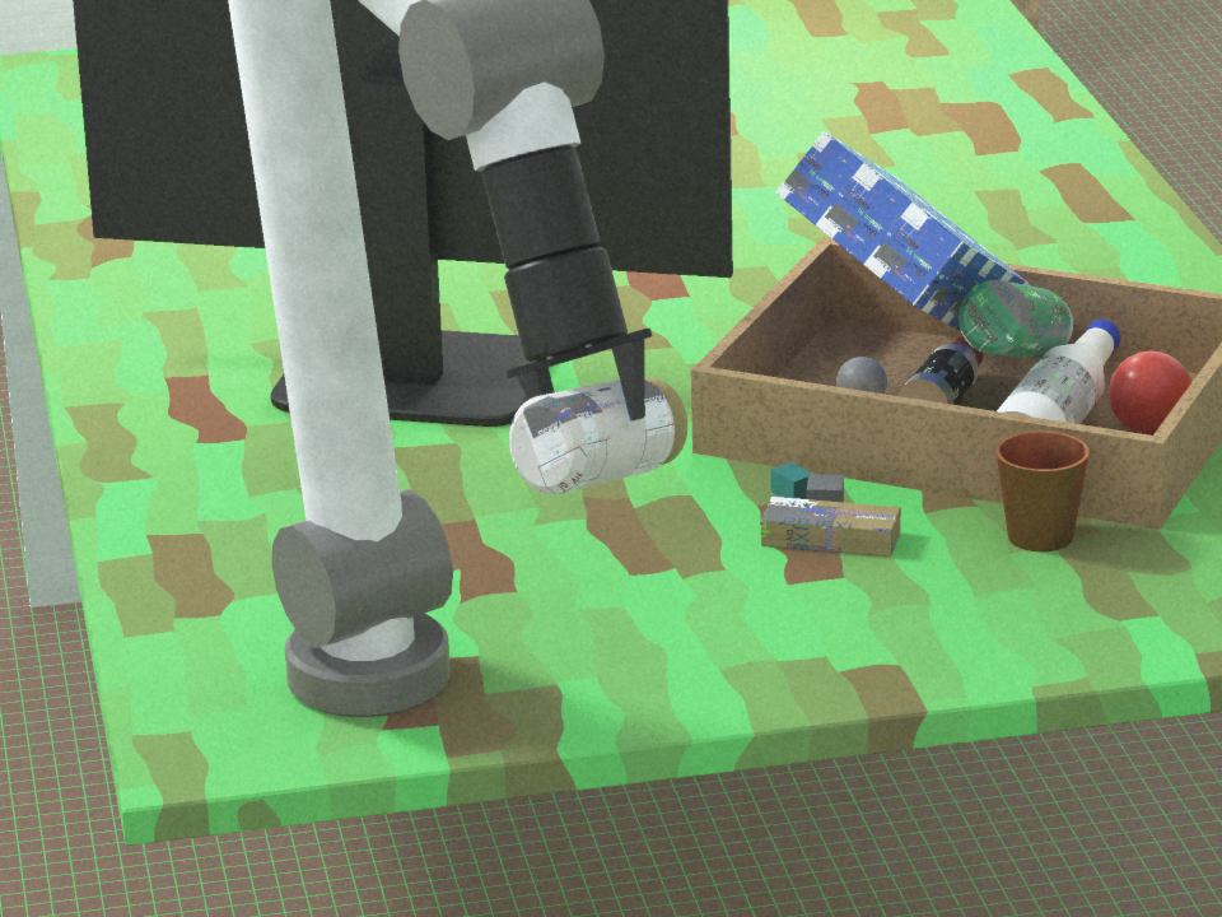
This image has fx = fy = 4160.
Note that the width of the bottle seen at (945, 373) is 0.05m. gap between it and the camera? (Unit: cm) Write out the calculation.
True size ~ 5.0 cm (given)
Opposite edges: (925, 361), (963, 393)
Apparent size = sqrt((963 - 925)**2 + (393 - 361)**2) = 50 px
Distance from the camera = focal length * true size / apparent size = 4160 * 5.0 / 50 = 416.0 cm
